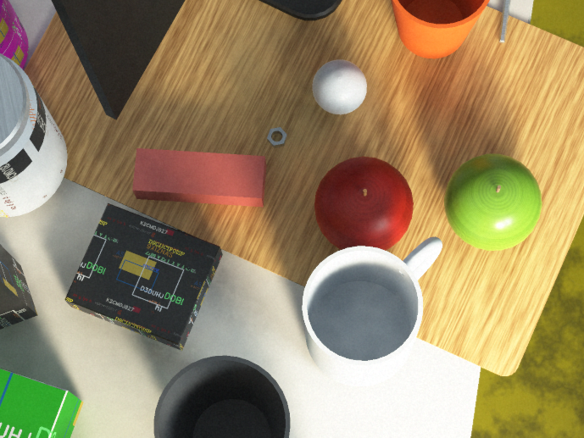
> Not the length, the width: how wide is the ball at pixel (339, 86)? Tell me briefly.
39 millimetres wide.
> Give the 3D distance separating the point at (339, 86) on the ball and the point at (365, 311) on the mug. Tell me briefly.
Close to 161 millimetres.
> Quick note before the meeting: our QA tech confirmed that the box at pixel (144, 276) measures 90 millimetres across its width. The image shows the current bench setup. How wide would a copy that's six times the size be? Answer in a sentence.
Going by the figure you gave, it's 540 millimetres.
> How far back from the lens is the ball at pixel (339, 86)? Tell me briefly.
1085 millimetres from the camera.
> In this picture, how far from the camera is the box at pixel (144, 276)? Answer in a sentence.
The depth is 1061 millimetres.
